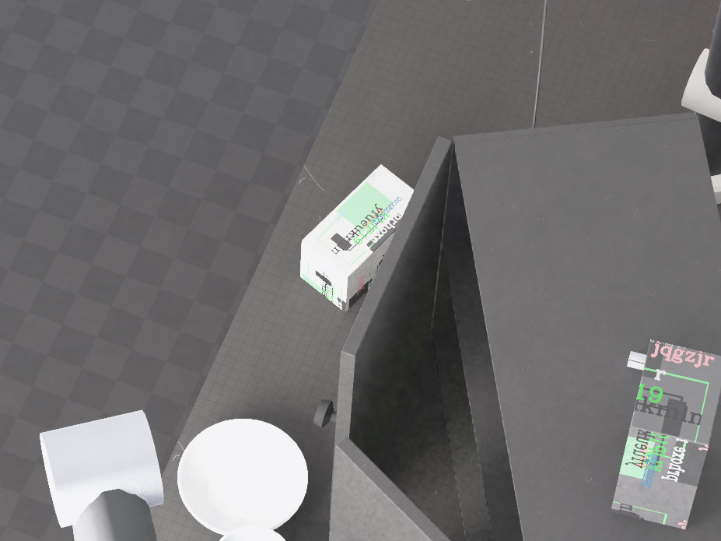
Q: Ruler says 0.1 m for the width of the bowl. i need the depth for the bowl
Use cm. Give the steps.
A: Real span = 10.0 cm (as stated)
Edges: (177, 482), (306, 468)
Apparent span = √((306 − 177)² + (482 − 468)²) = 130 px
Focal length ≈ 3580 px
Distance from the camera = focal length × real span ÷ apparent span = 3580 × 10.0 ÷ 130 = 275.4 cm
